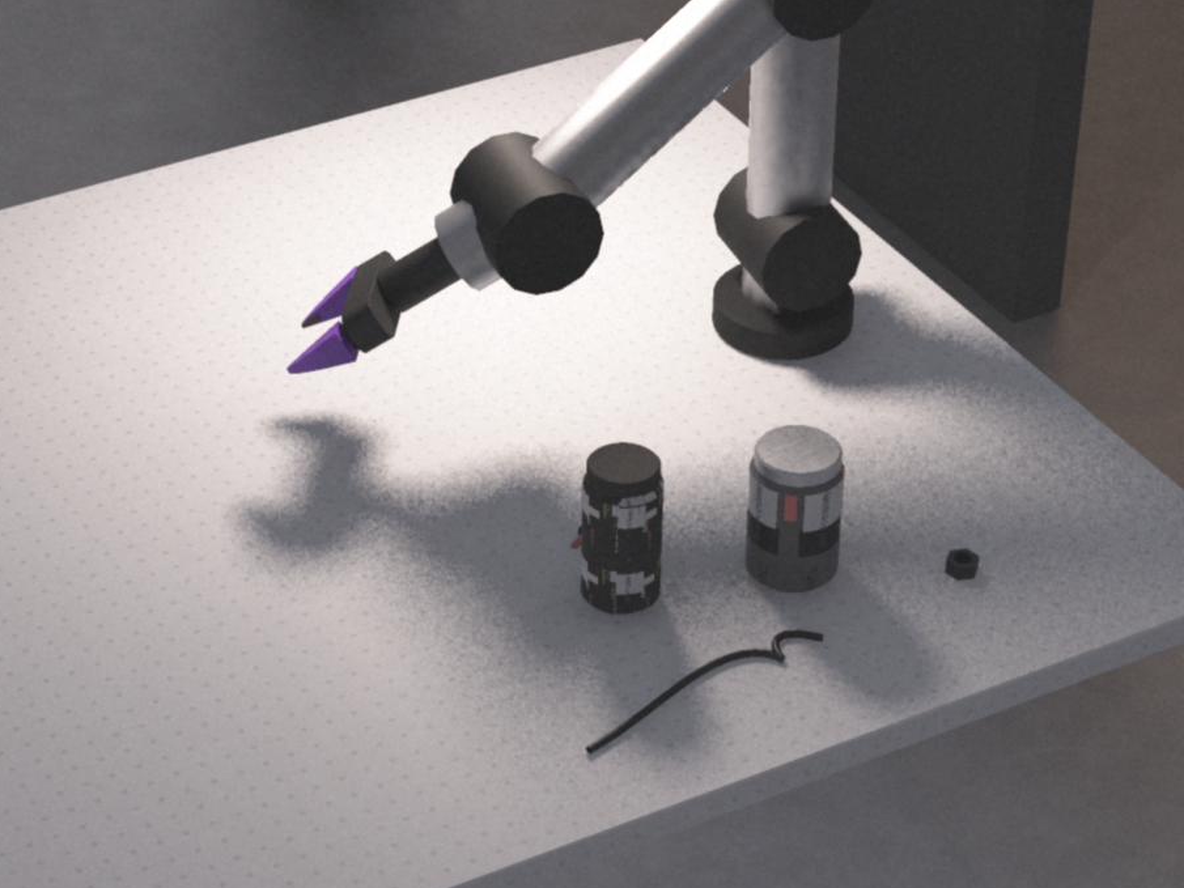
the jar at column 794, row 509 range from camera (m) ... 2.91
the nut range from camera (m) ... 2.98
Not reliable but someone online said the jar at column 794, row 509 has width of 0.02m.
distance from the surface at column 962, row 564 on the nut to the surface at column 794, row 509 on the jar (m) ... 0.17
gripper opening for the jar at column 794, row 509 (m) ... 0.08
